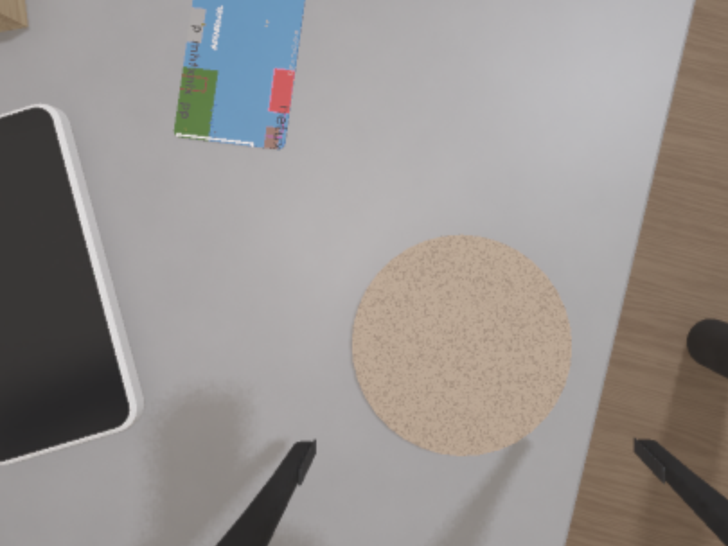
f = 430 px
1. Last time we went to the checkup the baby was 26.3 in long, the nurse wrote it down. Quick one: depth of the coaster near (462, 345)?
About 7.7 in
